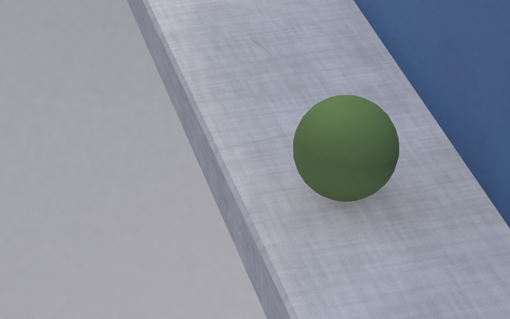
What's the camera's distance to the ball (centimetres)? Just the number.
55.4
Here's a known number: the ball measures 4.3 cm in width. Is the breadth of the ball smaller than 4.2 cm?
No
